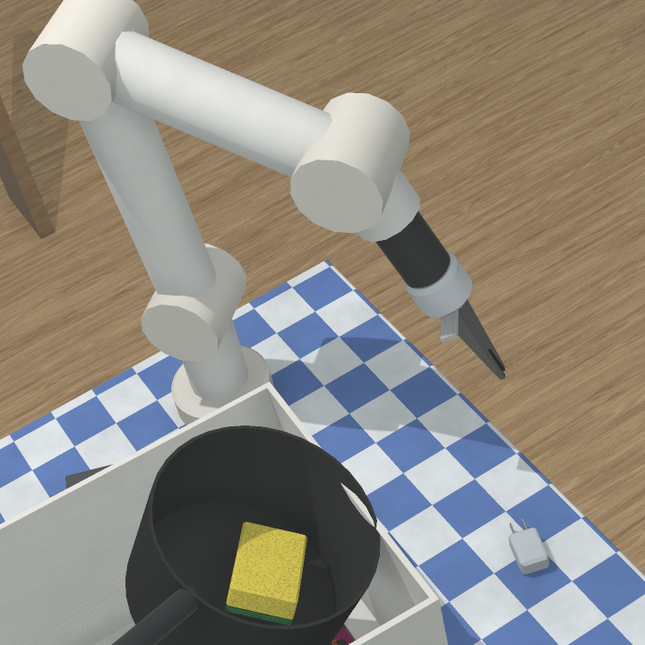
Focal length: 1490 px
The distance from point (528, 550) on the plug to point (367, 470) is 0.21 meters.
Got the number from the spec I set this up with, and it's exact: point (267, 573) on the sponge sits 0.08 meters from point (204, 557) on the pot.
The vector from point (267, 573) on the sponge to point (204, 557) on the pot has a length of 0.08 meters.
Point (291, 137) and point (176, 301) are 0.3 meters apart.
